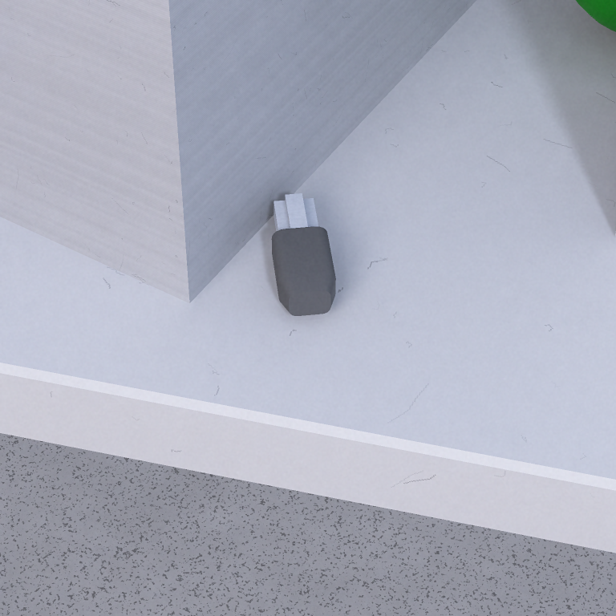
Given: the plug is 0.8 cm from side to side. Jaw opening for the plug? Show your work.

Actual span: about 0.8 cm (given)
So the width is 0.8 cm.
